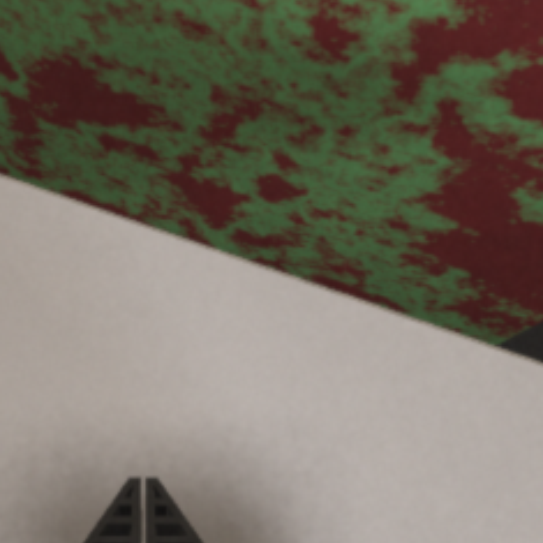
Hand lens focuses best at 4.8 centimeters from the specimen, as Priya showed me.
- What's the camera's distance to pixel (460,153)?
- approximately 62.2 centimeters
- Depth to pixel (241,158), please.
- approximately 71.7 centimeters
